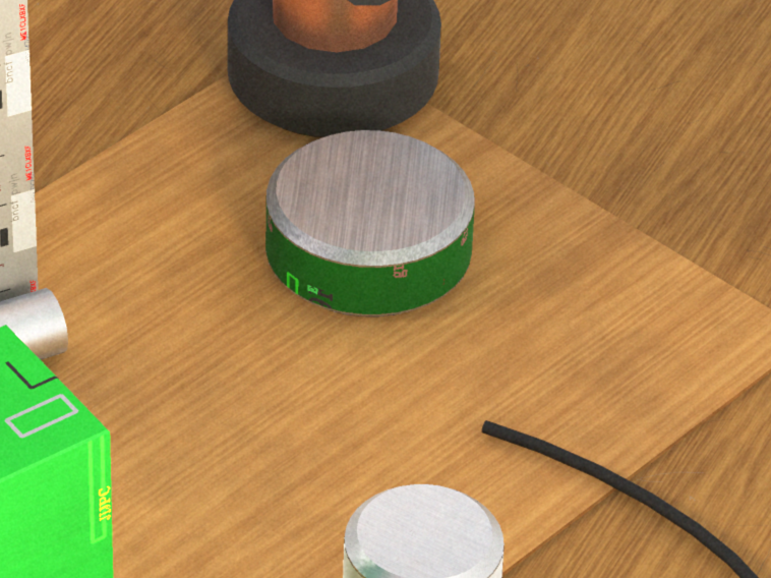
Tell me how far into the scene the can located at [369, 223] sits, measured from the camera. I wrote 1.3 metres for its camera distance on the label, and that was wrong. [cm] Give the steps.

Real size ≈ 8.4 cm
Edge pixels: (265, 223), (473, 223)
Size in pixels = 473 - 265 = 208 px
Focal length ≈ 3840 px
Distance from the camera = focal length * real size / size in pixels = 3840 * 8.4 / 208 = 155.1 cm
